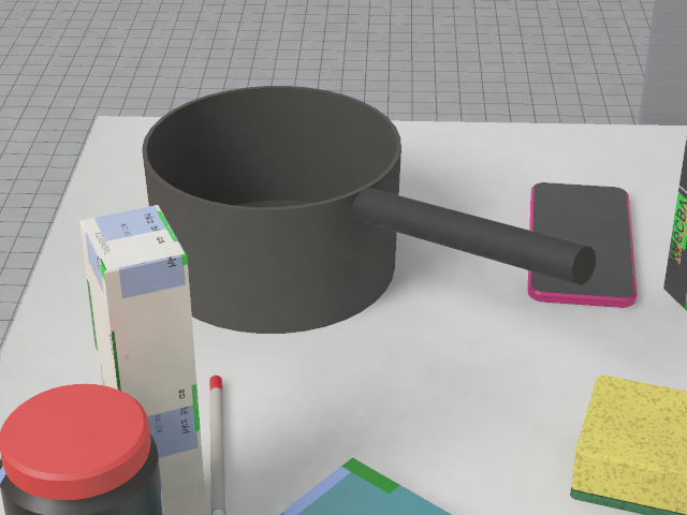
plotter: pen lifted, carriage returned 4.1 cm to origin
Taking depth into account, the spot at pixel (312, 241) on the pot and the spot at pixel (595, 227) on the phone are 23.5 cm apart.
